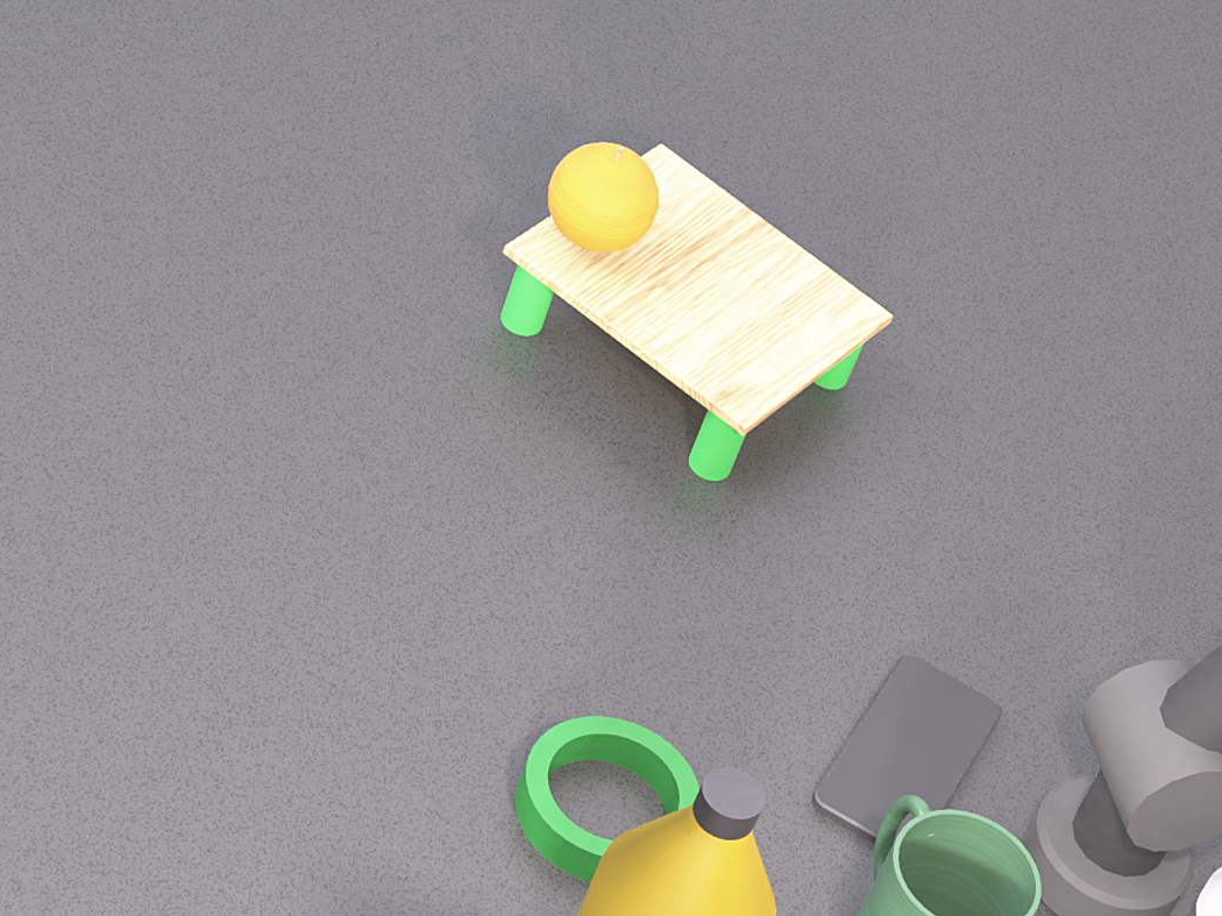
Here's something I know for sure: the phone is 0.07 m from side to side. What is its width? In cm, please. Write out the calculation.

Physical size ≈ 7.0 cm (your figure)
No estimate is needed, so the answer is 7.0 cm.
